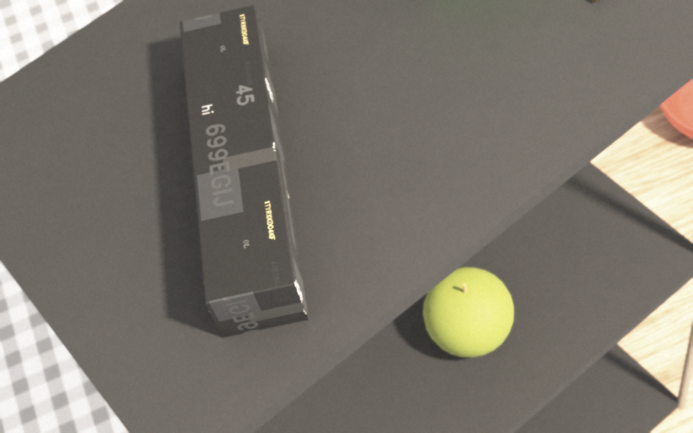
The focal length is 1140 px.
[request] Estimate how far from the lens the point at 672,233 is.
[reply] 85 cm
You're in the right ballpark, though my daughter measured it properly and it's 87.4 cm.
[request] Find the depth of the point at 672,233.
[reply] 87.4 cm
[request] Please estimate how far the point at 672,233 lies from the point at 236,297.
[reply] 44.3 cm
